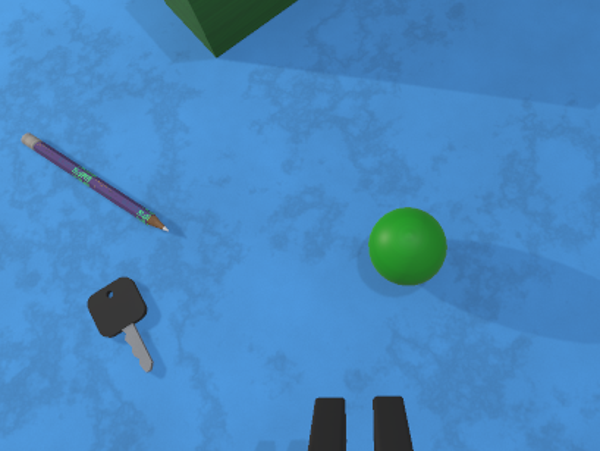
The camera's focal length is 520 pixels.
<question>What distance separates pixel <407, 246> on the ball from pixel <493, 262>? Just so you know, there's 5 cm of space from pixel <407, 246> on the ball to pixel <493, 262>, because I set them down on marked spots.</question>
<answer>5 cm</answer>
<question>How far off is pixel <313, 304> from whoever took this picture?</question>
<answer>22.6 cm</answer>
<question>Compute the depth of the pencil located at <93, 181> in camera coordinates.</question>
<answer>25.5 cm</answer>
